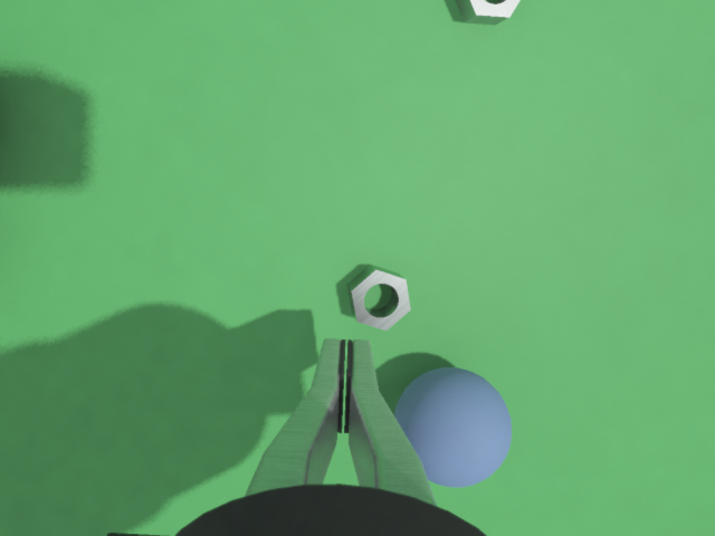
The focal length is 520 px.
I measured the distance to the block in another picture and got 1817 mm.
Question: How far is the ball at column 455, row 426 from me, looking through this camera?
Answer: About 165 mm.

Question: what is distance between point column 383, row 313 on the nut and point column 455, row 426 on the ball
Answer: About 45 mm.

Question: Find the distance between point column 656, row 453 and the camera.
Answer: About 227 mm.

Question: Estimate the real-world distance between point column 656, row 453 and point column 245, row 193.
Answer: About 201 mm.

